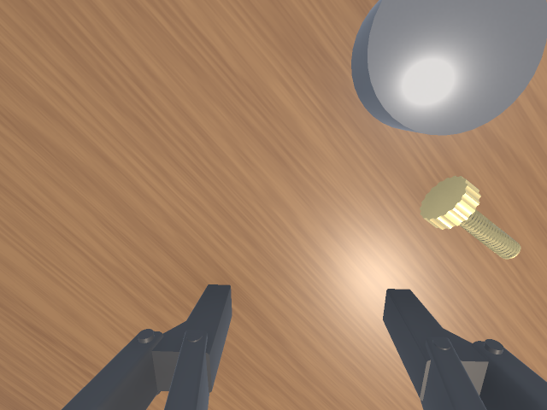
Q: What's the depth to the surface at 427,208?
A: 111 mm
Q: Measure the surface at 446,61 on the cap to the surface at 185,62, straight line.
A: 83 mm
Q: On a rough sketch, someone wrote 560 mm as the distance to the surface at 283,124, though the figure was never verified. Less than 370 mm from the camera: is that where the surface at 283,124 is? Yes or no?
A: yes
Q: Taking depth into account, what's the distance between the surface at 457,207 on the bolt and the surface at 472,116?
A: 29 mm
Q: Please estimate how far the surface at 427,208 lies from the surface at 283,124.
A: 62 mm
